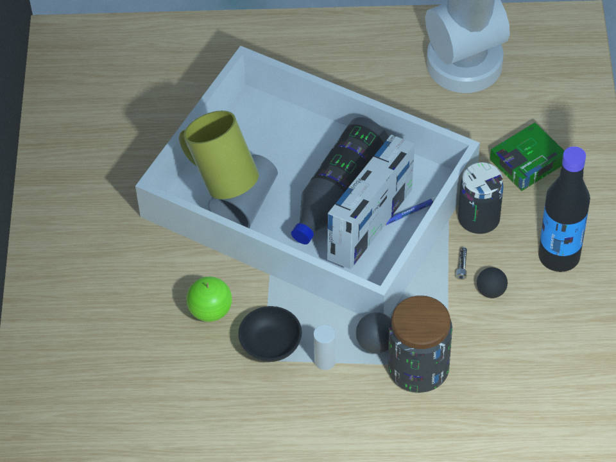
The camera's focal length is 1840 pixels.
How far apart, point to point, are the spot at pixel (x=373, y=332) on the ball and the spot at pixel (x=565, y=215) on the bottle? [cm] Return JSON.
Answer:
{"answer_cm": 31}
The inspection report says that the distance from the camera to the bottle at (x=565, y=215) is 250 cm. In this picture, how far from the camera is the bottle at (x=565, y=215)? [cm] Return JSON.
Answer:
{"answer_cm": 250}
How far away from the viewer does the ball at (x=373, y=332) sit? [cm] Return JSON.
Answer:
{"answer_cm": 250}
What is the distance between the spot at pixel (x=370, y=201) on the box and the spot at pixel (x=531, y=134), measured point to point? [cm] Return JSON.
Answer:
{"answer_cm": 32}
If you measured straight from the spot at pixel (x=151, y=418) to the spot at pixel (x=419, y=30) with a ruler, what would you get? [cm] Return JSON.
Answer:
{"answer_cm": 79}
